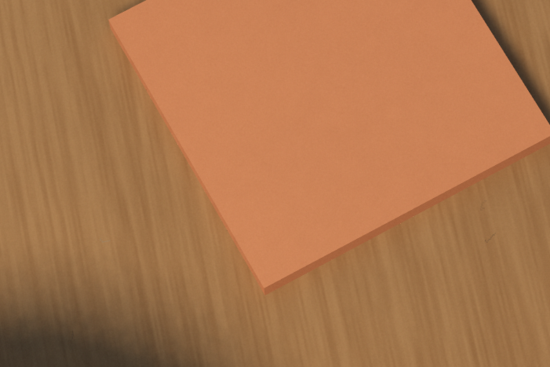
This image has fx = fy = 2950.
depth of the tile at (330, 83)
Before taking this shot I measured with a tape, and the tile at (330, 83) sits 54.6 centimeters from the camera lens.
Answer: 54.6 centimeters
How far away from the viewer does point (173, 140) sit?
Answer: approximately 54.8 centimeters
